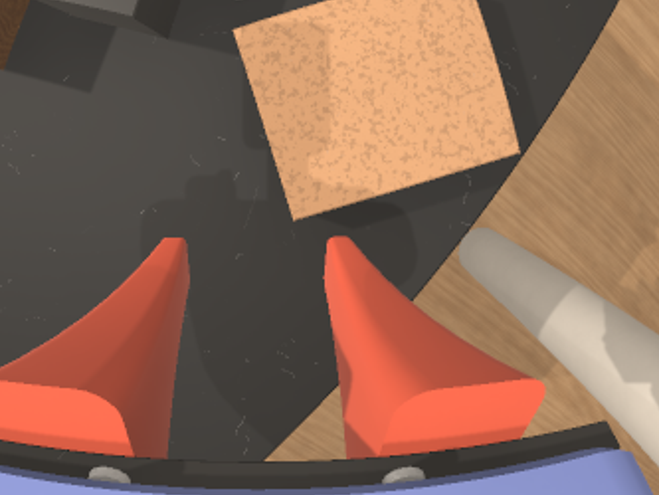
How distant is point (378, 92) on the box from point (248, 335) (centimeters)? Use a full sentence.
Point (378, 92) on the box and point (248, 335) are 13.5 cm apart.
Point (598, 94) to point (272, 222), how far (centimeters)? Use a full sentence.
The Euclidean distance from point (598, 94) to point (272, 222) measures 87.4 cm.
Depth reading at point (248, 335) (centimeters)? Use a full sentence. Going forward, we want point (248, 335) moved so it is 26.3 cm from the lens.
The distance between the lens and point (248, 335) is 24.4 cm.
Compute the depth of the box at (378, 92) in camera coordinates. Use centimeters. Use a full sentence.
Seen from the camera, the box at (378, 92) lies at a depth of 19 cm.
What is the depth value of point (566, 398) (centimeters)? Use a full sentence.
Measured from the camera, point (566, 398) is 99.6 cm away.
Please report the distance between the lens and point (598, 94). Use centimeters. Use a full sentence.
Measured from the camera, point (598, 94) is 83.6 cm away.
